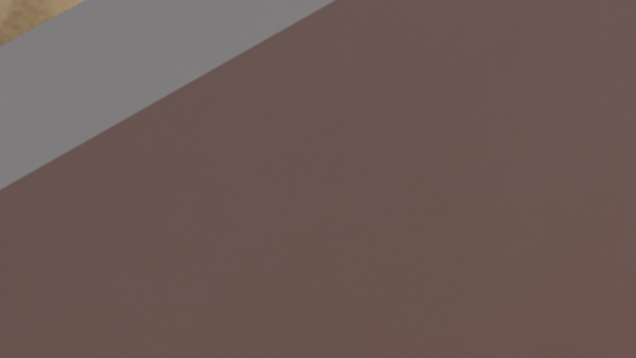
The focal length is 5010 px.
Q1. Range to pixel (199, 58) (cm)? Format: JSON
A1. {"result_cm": 53}

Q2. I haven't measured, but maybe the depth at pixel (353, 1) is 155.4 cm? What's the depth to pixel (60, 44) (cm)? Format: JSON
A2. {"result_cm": 53.3}

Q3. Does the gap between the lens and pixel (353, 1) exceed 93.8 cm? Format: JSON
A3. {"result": false}

